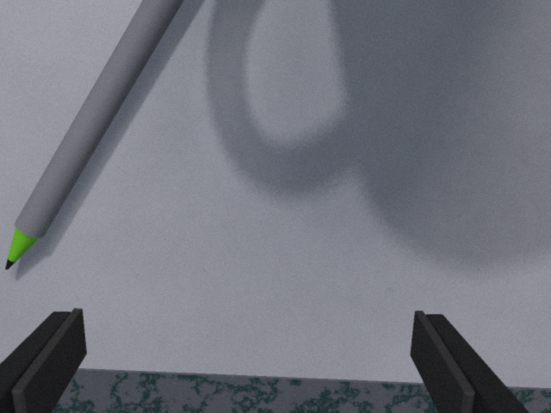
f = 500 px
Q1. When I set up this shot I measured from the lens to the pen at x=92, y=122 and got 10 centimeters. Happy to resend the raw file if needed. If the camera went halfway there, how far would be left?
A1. 5 centimeters

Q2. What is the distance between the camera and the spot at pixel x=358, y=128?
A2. approx. 10.8 centimeters

